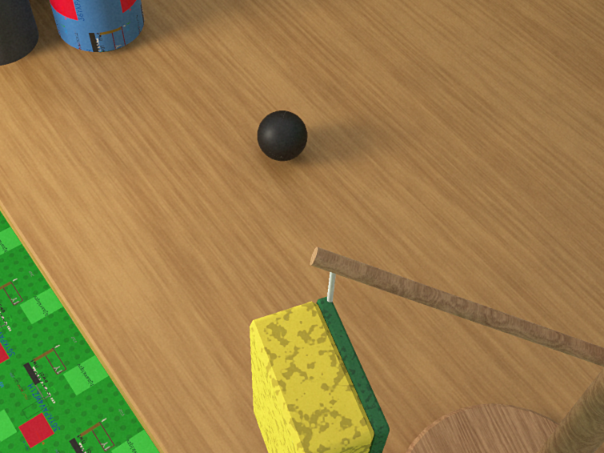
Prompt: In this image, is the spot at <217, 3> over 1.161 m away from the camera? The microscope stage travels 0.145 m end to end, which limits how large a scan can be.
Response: no

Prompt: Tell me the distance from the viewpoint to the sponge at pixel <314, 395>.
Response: The sponge at pixel <314, 395> sits 0.307 m from the camera.

